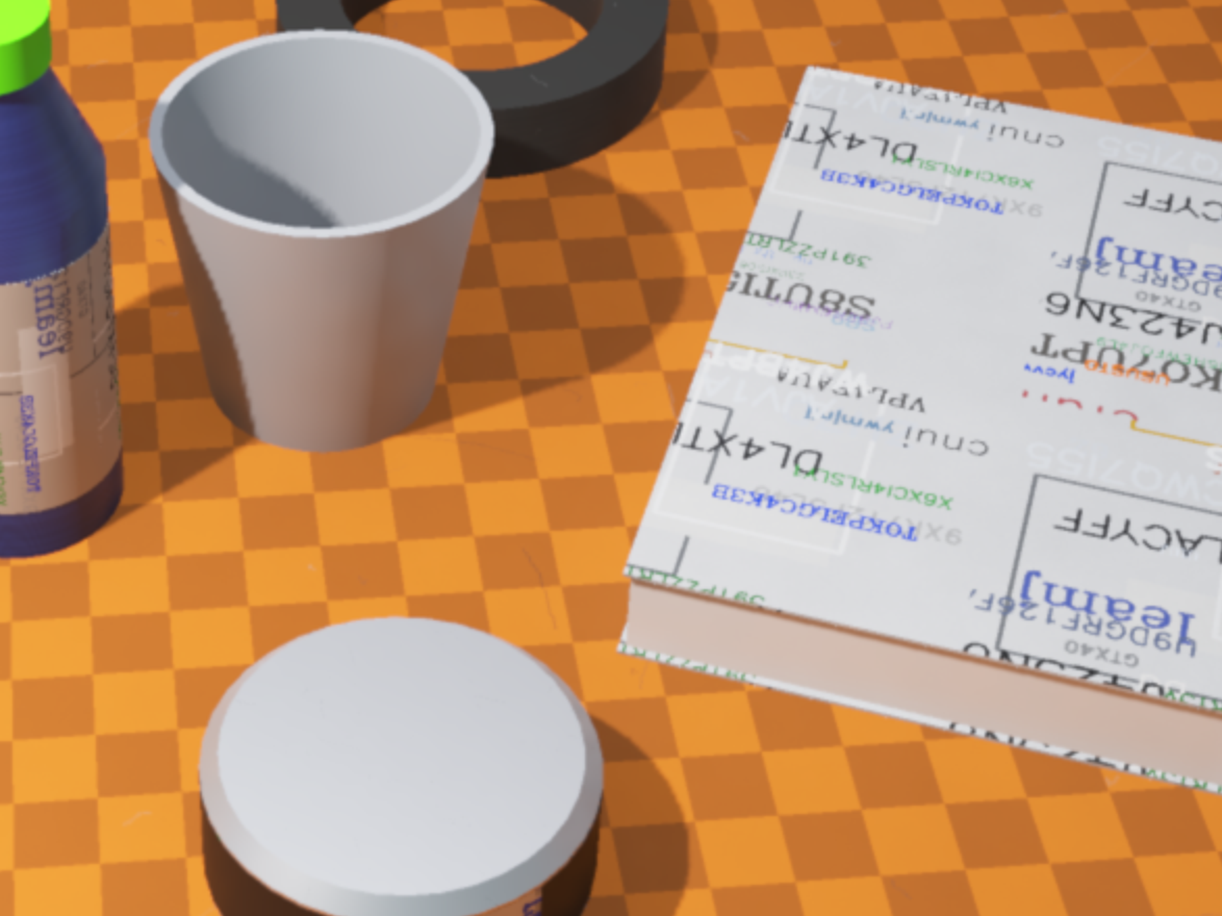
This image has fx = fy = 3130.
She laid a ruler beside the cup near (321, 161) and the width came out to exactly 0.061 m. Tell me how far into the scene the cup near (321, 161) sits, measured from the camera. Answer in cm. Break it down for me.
Physical size ≈ 6.1 cm (from the question)
Opposite edges: (181, 274), (478, 200)
Apparent size = √((478 − 181)² + (274 − 200)²) = 306 px
Depth = focal length × physical size / apparent size = 3130 × 6.1 / 306 = 62.4 cm
